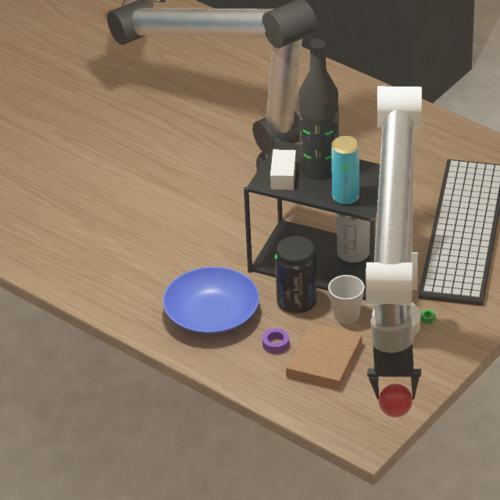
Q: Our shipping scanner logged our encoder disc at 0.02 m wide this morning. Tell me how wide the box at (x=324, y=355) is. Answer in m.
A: Around 0.11 m
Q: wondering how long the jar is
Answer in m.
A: Around 0.15 m
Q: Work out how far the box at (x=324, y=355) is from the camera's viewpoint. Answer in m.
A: Around 4.16 m
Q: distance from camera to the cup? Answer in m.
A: Around 4.28 m
